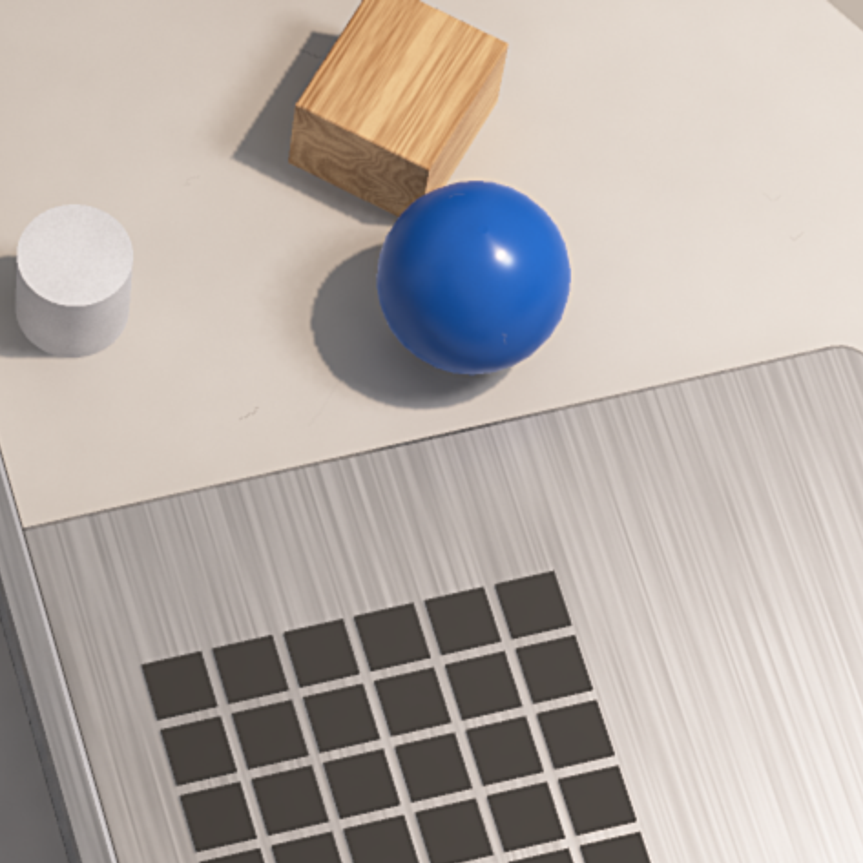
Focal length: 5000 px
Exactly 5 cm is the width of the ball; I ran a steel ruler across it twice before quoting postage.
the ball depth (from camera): 130 cm
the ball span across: 5 cm
